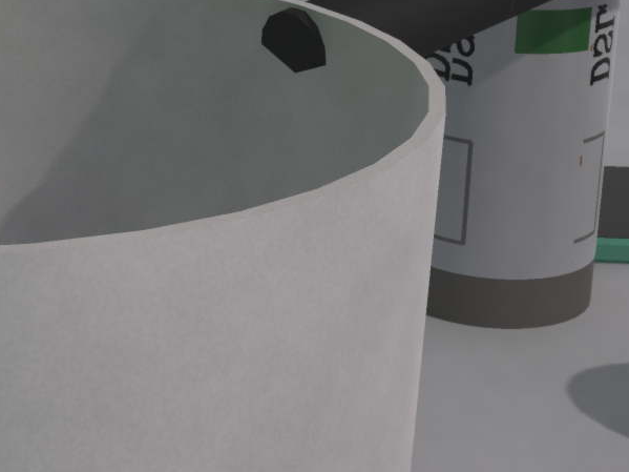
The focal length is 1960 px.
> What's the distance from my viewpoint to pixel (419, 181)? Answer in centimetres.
33.3 centimeters
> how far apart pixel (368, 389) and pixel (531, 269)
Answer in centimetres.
23 centimeters
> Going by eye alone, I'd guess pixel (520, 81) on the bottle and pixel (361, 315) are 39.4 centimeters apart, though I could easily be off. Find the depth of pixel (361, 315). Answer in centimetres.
32.2 centimeters
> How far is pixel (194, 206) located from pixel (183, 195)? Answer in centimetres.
0.4 centimeters
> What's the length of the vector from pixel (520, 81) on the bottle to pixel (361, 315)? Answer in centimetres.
22.5 centimeters
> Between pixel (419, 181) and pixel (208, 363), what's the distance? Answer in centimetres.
5.8 centimeters
